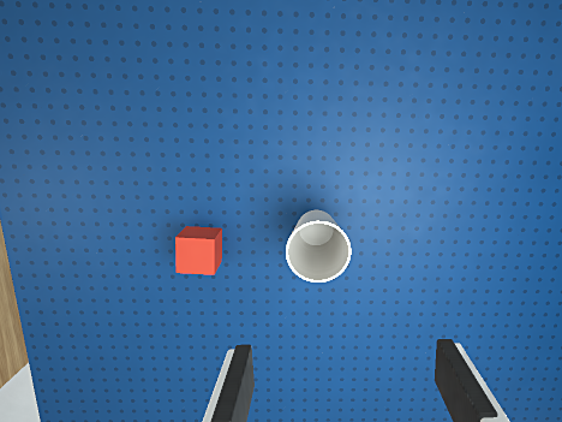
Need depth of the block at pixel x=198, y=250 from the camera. About 20.1 in.
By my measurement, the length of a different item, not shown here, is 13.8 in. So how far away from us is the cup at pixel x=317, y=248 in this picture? About 21.2 in.
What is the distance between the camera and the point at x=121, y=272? About 22.7 in.
